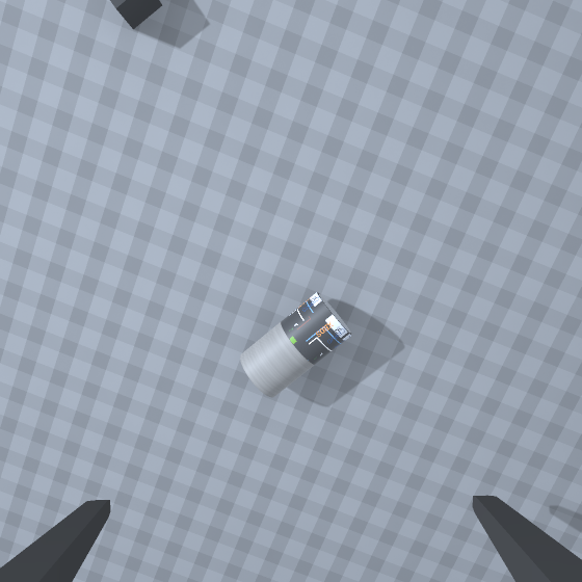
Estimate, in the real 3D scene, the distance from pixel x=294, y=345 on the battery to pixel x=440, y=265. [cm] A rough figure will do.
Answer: 10
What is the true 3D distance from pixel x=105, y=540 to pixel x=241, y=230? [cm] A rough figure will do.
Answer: 24
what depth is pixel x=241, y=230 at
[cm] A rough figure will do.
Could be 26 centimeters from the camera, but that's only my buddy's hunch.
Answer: 25
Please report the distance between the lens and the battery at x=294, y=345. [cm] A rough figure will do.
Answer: 22
